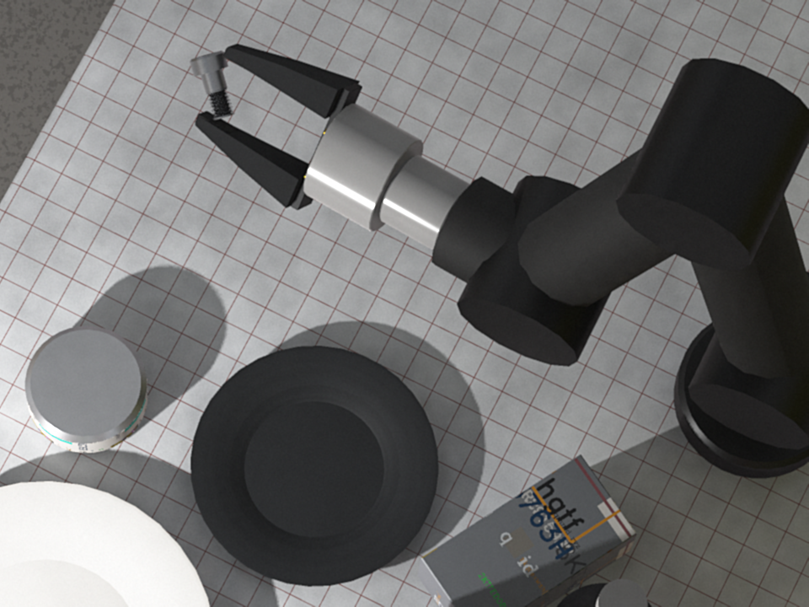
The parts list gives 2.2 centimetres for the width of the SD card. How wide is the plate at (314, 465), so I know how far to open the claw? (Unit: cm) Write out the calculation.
Distance ~ 248.8 cm
Edges: (190, 466), (437, 466)
Size in pixels = 437 - 190 = 247 px
Focal length ~ 3570 px
Real size = distance * size in pixels / focal length = 248.8 * 247 / 3570 = 17.2 cm
